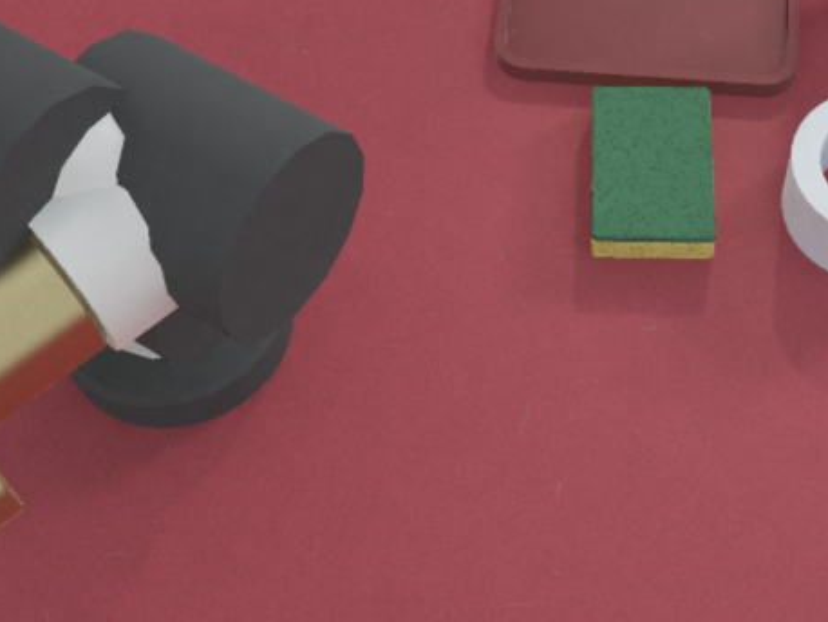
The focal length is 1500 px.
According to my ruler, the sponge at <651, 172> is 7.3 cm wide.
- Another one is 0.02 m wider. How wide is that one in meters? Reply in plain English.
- It works out to 0.093 m.
